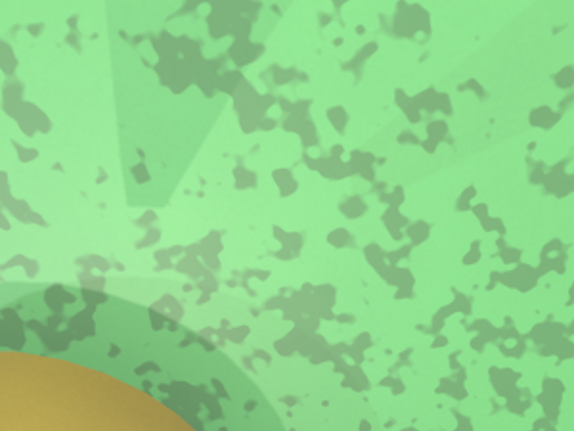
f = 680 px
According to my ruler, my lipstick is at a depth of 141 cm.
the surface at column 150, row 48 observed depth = 12 cm
